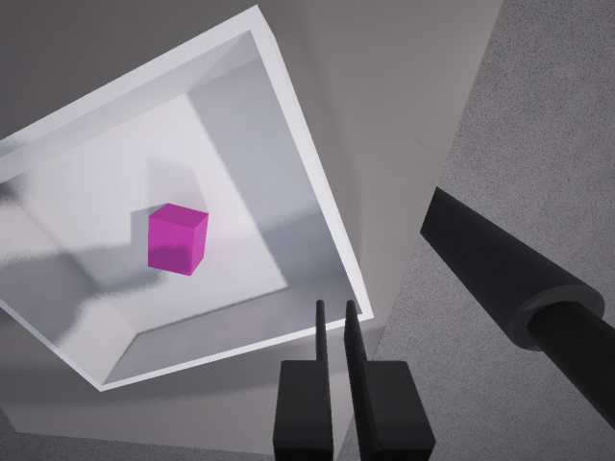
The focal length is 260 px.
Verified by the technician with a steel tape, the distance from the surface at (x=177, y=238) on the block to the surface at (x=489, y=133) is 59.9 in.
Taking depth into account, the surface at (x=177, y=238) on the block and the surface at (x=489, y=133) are 59.9 in apart.
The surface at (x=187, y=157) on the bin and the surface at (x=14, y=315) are 10.2 in apart.
